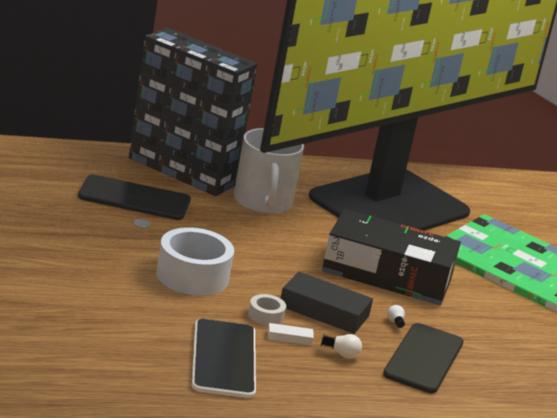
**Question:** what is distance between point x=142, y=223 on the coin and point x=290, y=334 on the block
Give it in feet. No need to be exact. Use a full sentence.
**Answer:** Between point x=142, y=223 on the coin and point x=290, y=334 on the block, the distance is 1 ft.

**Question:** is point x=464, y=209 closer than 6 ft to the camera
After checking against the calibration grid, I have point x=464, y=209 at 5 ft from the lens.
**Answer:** yes

